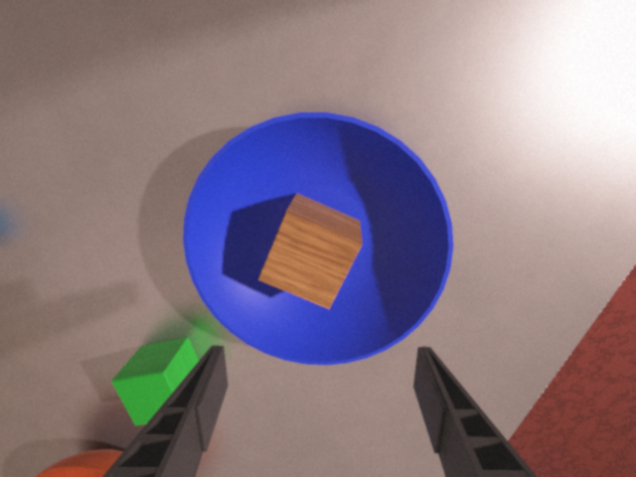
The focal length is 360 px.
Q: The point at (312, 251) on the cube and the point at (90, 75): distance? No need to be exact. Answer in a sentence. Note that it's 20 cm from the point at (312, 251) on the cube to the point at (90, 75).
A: In the real scene, the point at (312, 251) on the cube and the point at (90, 75) are separated by 20 cm, point to point.
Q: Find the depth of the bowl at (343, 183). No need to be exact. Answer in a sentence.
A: Relative to the camera, the bowl at (343, 183) sits at a depth of 26 cm.
